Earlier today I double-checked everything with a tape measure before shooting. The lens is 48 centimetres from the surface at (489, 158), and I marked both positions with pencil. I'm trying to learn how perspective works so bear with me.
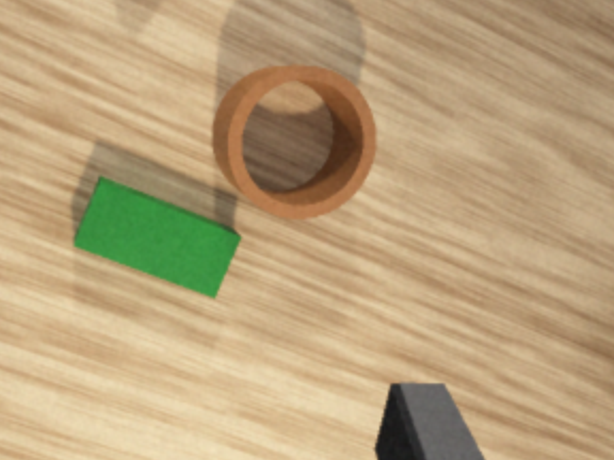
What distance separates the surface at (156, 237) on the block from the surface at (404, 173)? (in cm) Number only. 17.9
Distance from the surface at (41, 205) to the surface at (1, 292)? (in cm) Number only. 6.2
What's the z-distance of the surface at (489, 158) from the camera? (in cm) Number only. 48
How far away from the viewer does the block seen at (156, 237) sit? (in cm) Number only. 39
